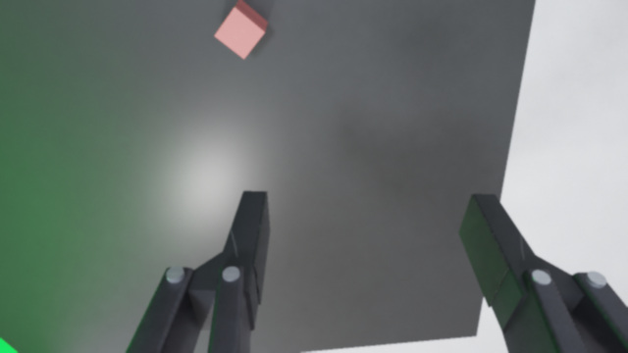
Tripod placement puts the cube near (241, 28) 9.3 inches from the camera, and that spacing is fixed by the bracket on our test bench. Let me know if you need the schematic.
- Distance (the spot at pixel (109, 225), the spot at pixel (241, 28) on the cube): 9.4 inches
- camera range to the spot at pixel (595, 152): 35.8 inches
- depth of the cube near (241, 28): 9.3 inches
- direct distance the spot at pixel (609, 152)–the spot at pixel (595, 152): 1.4 inches
